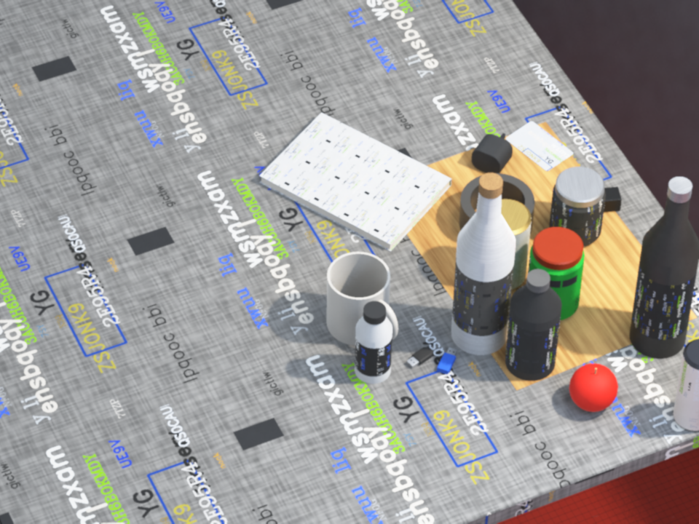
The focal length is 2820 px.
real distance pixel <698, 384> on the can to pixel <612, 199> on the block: 0.4 metres
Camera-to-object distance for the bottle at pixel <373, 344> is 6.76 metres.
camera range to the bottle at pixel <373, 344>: 6.76 metres
